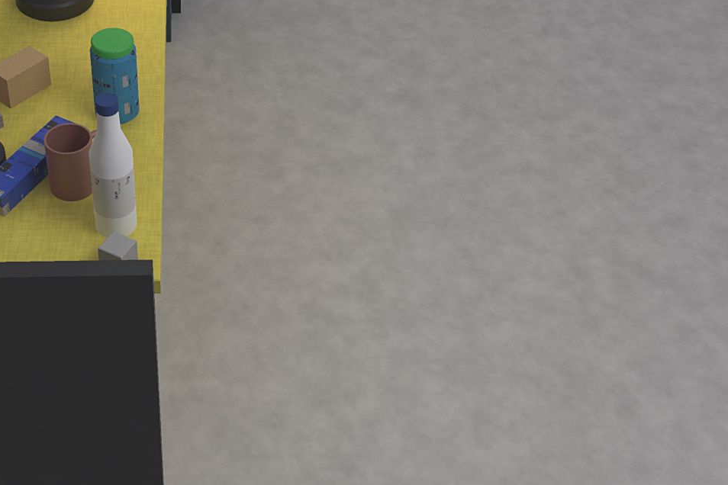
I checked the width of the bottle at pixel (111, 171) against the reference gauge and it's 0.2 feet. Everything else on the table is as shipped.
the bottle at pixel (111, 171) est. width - 0.2 feet
